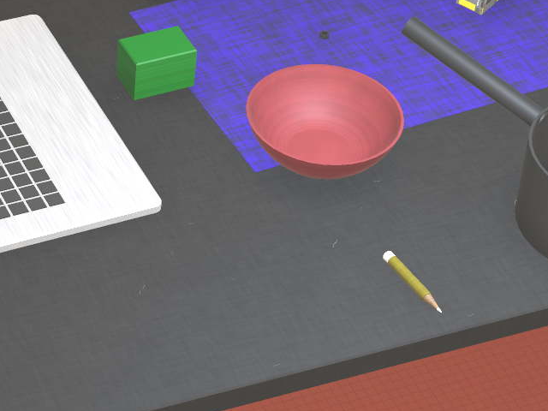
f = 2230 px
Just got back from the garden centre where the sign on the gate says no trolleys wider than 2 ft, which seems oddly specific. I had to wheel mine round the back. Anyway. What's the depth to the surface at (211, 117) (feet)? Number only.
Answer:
7.6
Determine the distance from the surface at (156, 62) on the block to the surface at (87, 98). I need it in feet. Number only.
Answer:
0.3
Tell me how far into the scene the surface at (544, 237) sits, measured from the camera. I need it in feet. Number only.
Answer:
7.2
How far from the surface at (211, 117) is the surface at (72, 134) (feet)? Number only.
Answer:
0.5
